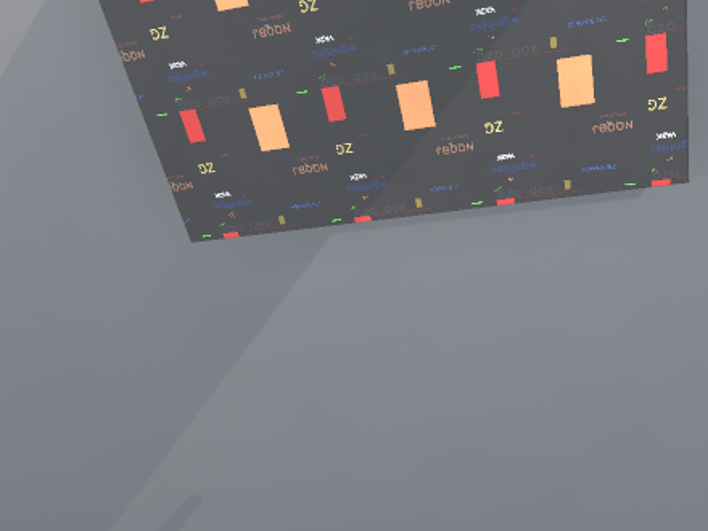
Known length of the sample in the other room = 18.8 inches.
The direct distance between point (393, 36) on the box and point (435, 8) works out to 0.6 inches.
